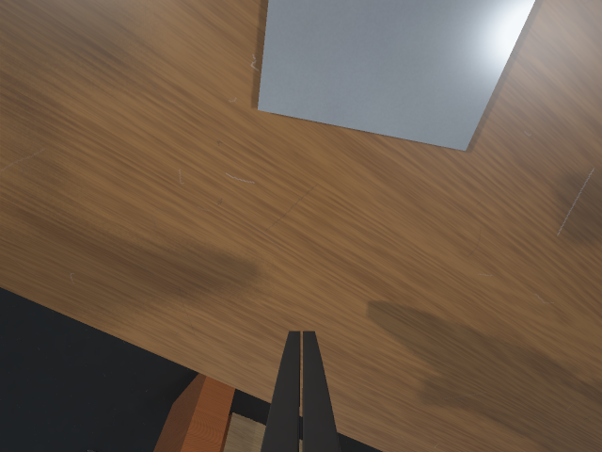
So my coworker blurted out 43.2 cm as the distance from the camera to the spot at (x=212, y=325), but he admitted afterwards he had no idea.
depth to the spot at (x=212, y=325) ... 17.7 cm
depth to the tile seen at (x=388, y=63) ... 10 cm
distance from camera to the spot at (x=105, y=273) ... 16.1 cm
